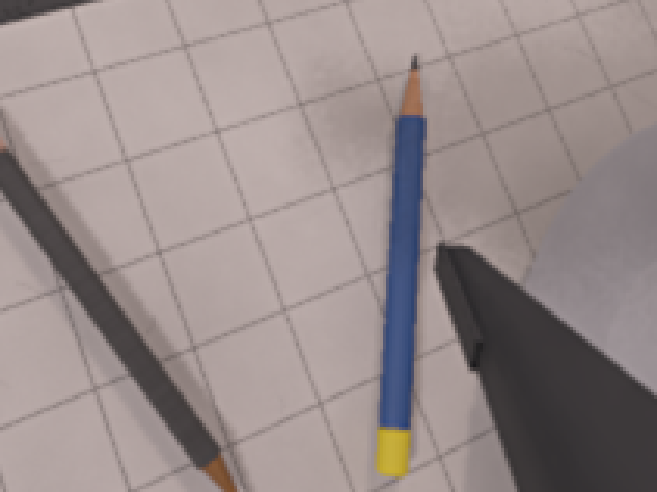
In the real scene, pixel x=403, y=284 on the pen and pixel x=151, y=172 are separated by 90 mm, point to point.
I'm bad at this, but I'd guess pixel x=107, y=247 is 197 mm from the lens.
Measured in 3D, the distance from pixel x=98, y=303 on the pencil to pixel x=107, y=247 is 19 mm.
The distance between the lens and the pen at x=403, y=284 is 232 mm.
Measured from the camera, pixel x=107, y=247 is 212 mm away.
